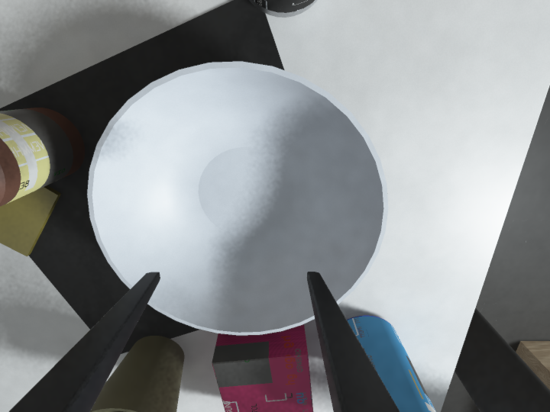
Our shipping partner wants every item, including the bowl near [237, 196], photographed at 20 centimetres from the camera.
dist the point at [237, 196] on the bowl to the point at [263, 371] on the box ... 15.4 centimetres
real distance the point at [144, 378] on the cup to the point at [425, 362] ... 29.2 centimetres
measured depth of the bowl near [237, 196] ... 24.4 centimetres
